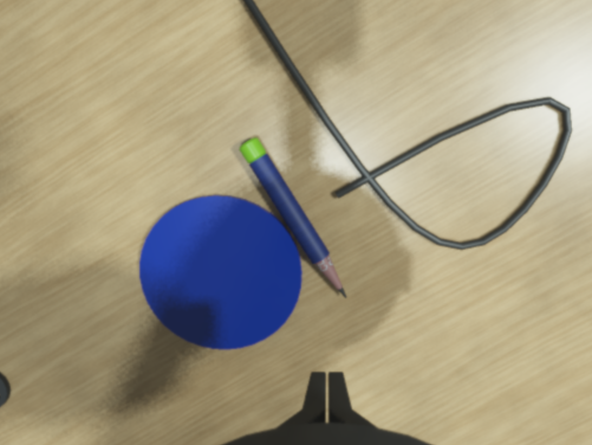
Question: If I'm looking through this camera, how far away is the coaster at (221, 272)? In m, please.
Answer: 0.235 m.

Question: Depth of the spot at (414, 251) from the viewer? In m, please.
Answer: 0.231 m.

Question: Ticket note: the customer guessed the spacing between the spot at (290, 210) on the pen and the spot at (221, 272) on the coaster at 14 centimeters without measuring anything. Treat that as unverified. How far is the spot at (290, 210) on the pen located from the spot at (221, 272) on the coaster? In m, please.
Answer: 0.051 m.

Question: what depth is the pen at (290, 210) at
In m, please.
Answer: 0.219 m.

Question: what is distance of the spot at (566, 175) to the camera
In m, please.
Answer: 0.218 m.

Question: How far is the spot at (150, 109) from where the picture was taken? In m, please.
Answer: 0.223 m.

